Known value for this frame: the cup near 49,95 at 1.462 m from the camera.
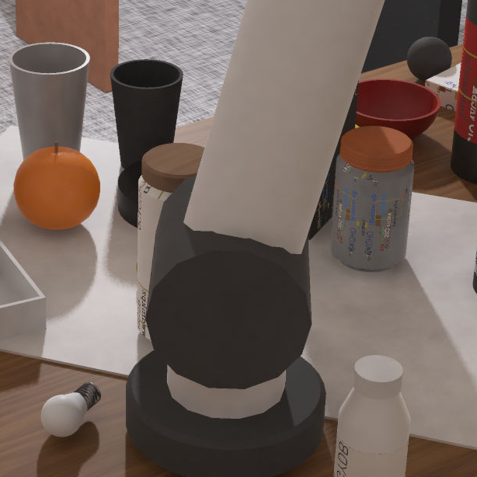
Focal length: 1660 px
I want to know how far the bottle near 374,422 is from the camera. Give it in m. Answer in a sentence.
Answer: The depth at the bottle near 374,422 is 1.03 m.
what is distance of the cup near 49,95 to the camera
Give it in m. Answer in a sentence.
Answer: The depth at the cup near 49,95 is 1.462 m.
